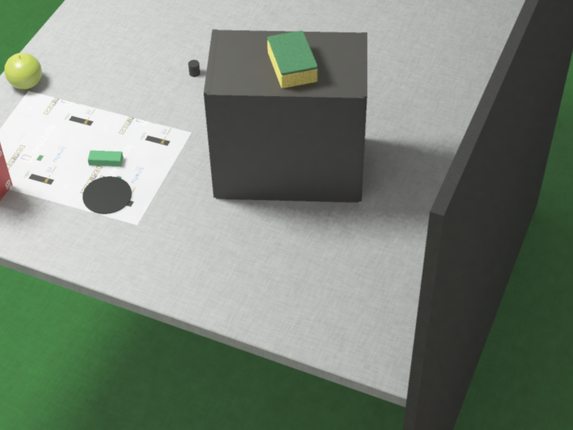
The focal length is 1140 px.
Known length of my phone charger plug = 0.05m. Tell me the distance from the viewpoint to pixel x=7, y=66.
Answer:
Roughly 2.41m
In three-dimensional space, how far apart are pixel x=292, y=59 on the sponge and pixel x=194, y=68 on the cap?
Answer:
Roughly 0.47m
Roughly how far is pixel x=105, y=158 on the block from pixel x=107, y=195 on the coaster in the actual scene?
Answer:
Roughly 0.09m
